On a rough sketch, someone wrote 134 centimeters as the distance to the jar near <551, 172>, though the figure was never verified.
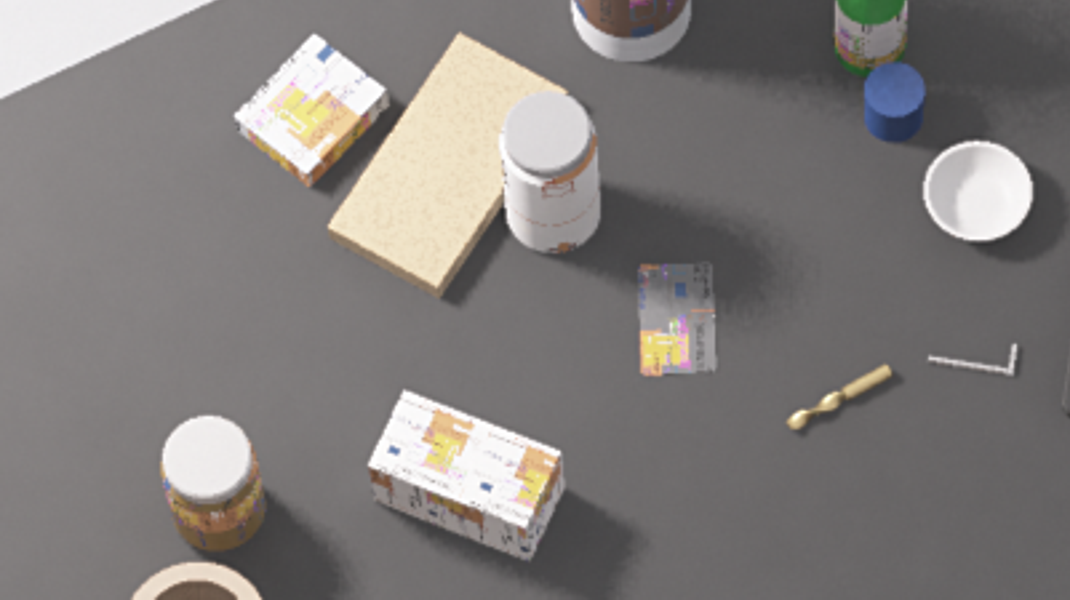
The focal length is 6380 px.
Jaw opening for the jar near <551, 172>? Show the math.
Distance ≈ 454.7 cm
Opposite edges: (502, 175), (595, 169)
Span in the image = √((595 - 502)² + (175 - 169)²) = 93 px
Real span = distance · span in the image / focal length = 454.7 · 93 / 6380 = 6.6 cm
